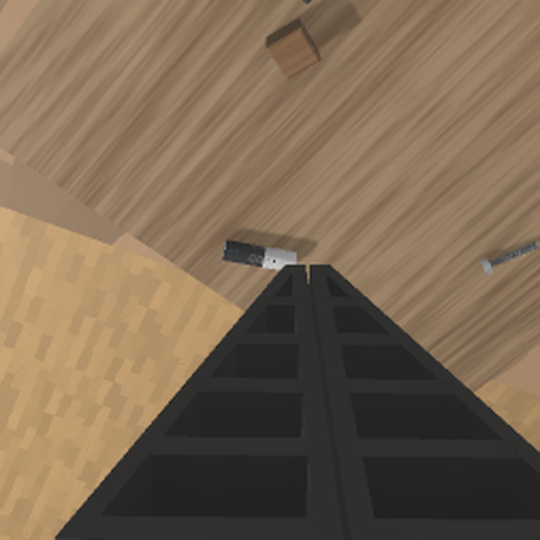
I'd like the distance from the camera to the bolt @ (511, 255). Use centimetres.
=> 49.9cm
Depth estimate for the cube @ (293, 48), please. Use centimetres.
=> 39.1cm
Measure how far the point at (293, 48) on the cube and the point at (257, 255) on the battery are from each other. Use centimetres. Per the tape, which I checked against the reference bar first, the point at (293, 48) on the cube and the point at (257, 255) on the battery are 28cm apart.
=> 28cm
